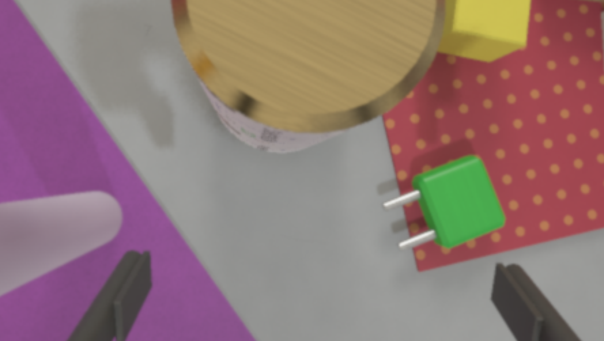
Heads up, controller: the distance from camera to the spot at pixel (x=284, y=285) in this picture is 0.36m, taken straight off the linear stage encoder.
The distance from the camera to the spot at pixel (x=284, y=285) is 0.36m.
